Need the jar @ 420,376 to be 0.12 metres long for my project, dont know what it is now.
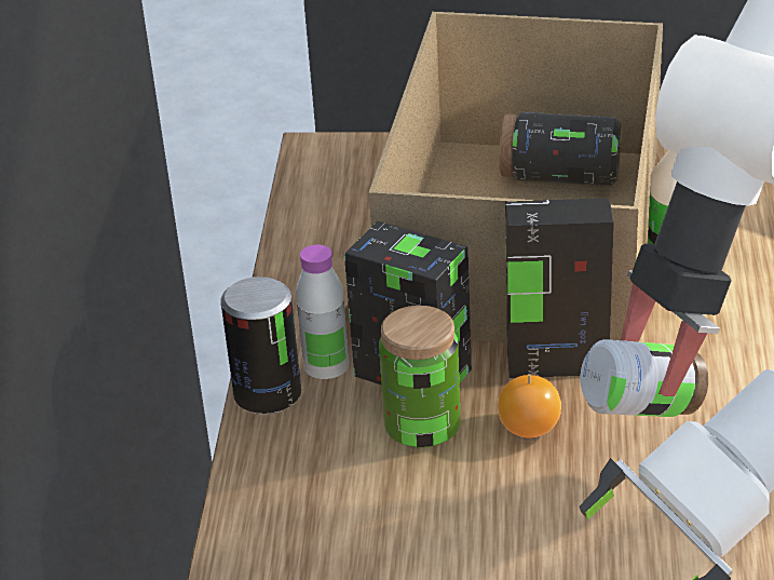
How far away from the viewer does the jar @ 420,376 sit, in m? 1.62
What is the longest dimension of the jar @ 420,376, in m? 0.13
